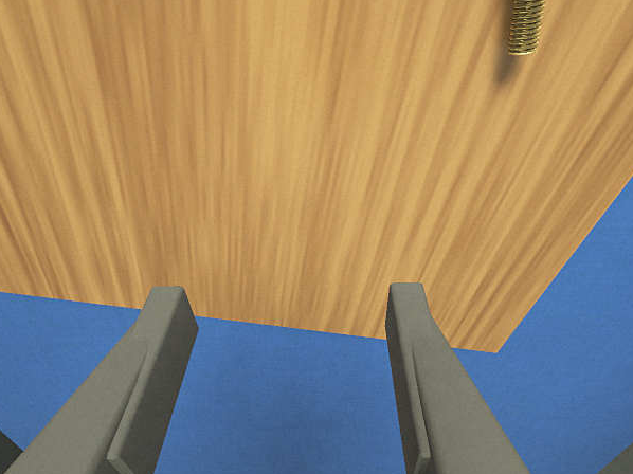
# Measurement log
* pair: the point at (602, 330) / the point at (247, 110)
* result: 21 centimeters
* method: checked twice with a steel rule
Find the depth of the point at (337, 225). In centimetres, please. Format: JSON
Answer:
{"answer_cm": 16.4}
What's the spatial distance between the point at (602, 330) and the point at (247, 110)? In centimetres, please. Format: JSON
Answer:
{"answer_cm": 21}
